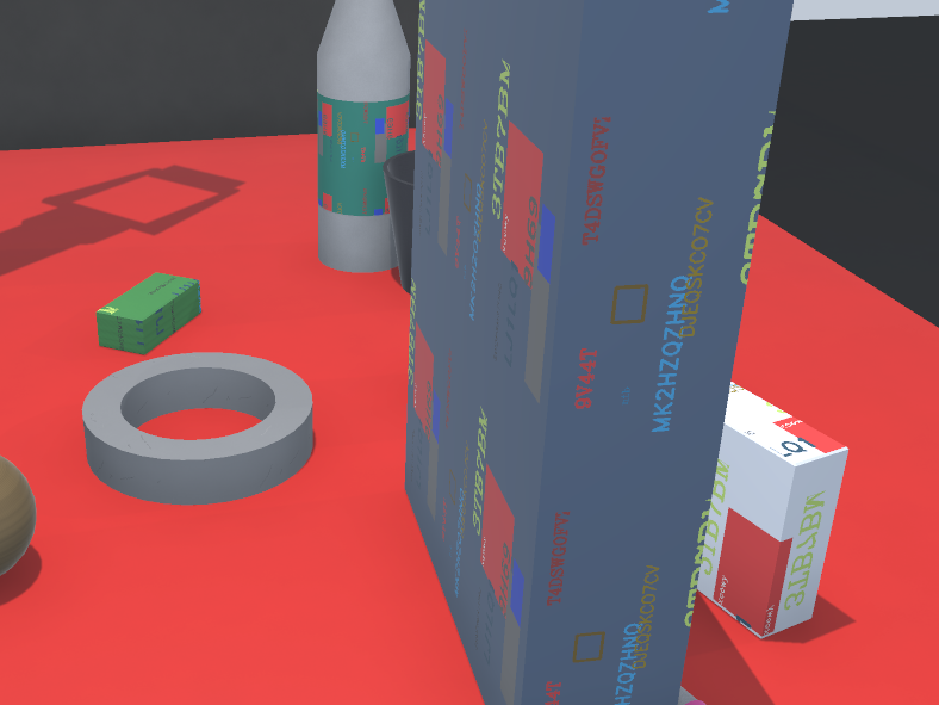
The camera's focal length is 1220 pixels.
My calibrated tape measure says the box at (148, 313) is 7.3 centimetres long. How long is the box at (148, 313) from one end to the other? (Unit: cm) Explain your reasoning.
True size ≈ 7.3 cm (from the question)
So the length is 7.3 cm.
